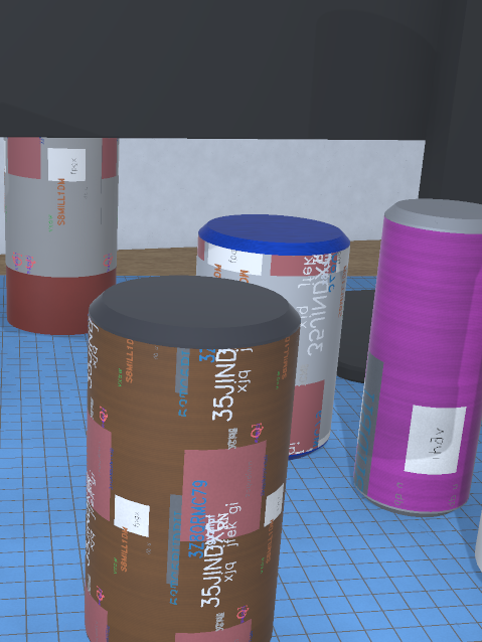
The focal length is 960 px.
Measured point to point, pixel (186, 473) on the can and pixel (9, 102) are 321 mm apart.
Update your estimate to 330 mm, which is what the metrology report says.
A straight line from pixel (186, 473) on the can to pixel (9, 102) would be 330 mm long.
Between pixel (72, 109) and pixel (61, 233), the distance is 101 mm.
